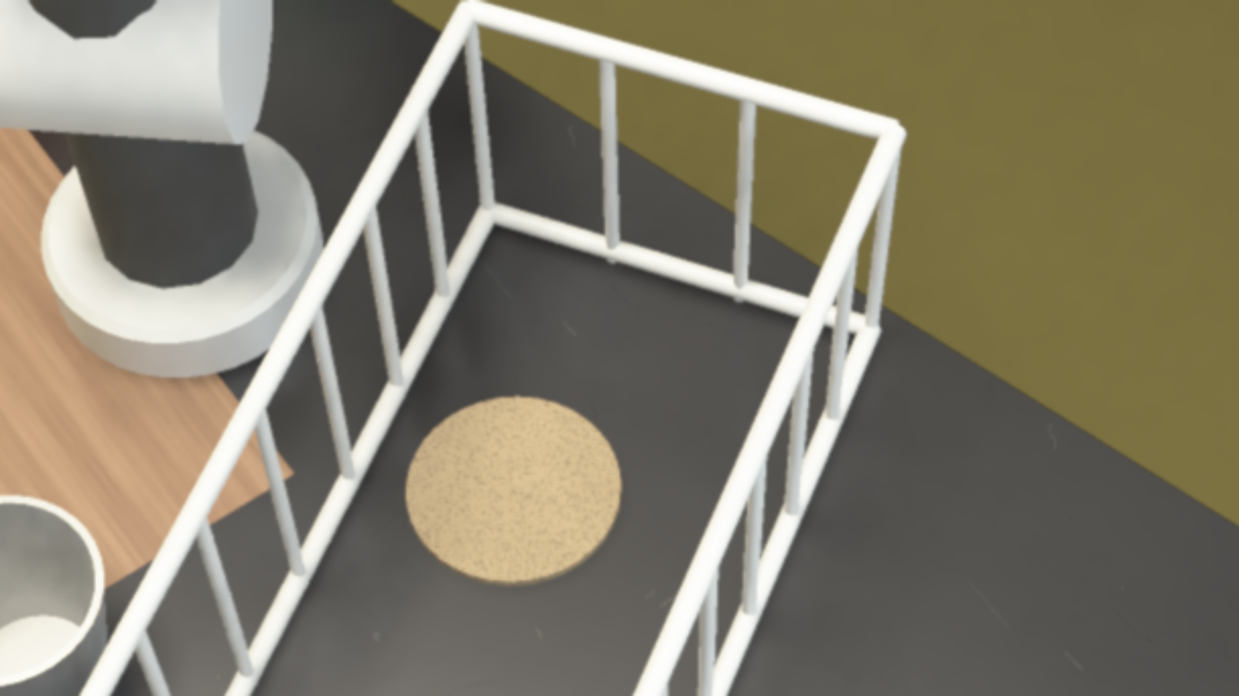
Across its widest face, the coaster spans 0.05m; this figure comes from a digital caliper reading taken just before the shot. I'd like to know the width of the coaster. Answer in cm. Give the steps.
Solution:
True size = 5.0 cm (from the question)
No estimate is needed, so the answer is 5.0 cm.
